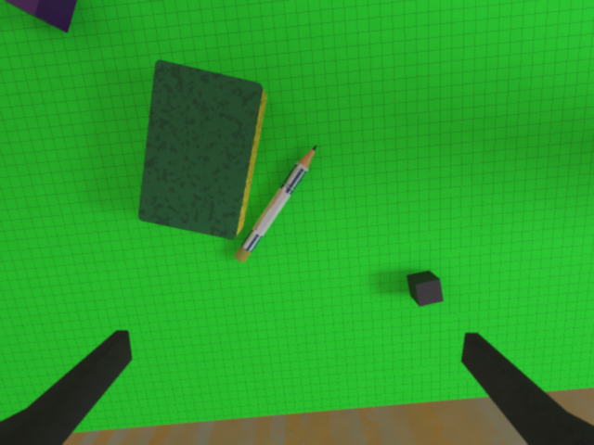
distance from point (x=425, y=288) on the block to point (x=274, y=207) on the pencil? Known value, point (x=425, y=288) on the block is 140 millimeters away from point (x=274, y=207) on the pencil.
You said it's 140 millimeters.
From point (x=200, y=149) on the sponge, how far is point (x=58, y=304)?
201 millimeters
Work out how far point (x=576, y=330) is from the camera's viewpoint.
The depth is 274 millimeters.
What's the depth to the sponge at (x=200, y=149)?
The depth is 207 millimeters.
